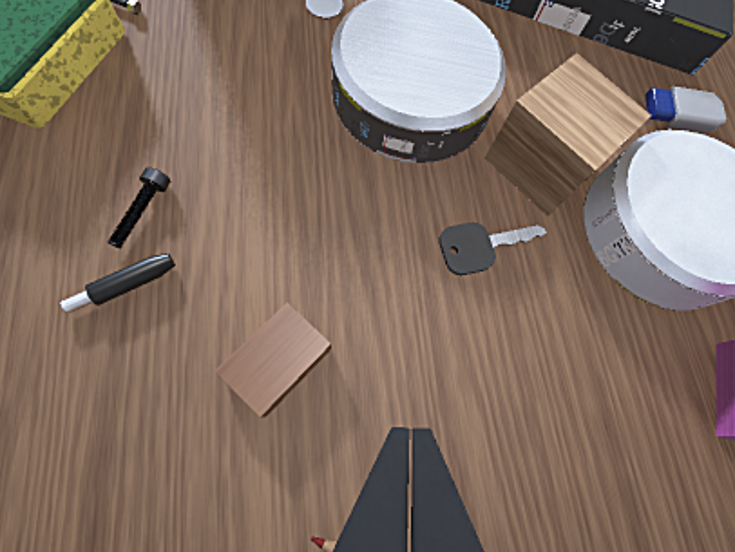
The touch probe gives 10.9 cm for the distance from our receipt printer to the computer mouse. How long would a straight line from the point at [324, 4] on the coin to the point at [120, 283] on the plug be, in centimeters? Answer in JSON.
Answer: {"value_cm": 18.7}
